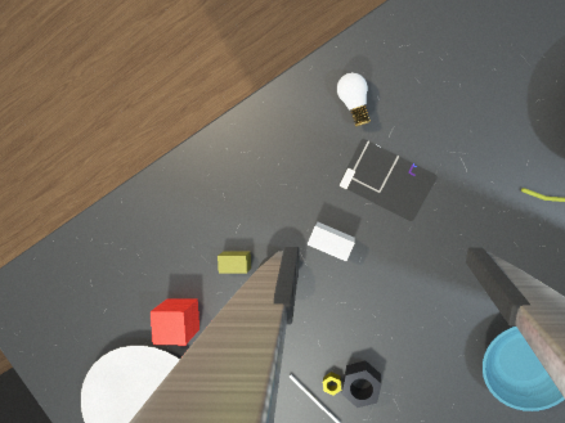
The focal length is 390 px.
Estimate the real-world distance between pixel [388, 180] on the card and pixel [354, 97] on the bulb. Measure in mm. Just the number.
91
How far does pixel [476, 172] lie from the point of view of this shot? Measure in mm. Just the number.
371
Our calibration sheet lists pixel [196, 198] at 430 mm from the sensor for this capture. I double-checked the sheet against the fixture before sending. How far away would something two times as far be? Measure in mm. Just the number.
860
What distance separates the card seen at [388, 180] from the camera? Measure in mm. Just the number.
386
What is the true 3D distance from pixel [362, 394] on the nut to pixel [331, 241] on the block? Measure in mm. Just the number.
176
